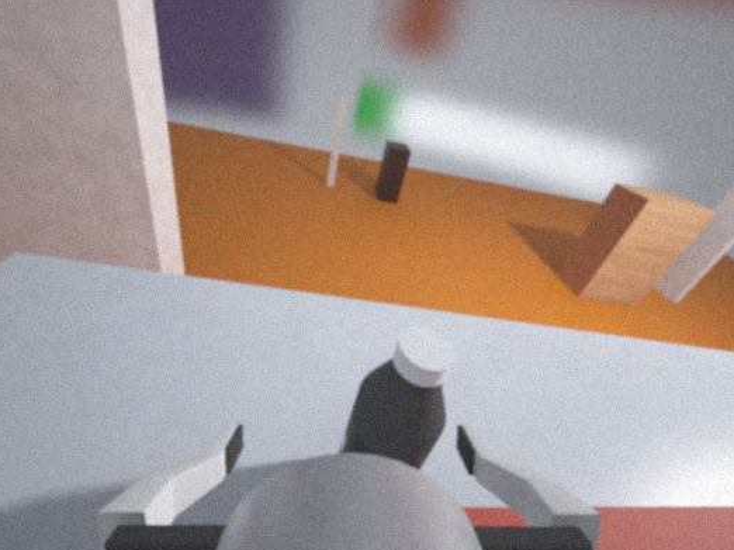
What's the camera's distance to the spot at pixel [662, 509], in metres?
0.31 m

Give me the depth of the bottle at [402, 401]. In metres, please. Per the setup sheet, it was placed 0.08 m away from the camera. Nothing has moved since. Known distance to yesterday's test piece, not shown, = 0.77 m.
0.08 m

